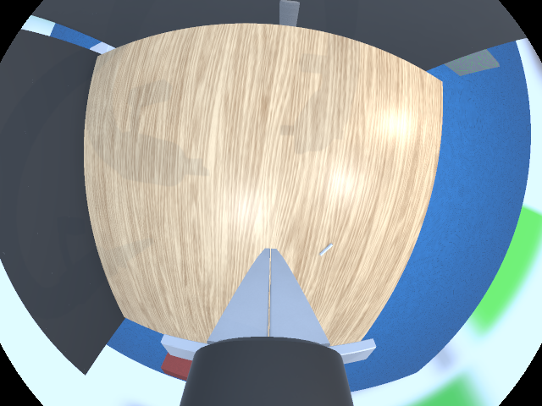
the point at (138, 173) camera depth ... 350 millimetres
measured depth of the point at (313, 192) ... 350 millimetres
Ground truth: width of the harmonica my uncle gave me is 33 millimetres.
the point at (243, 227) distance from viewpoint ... 375 millimetres
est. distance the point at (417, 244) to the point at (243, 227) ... 1786 millimetres
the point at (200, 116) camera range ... 315 millimetres
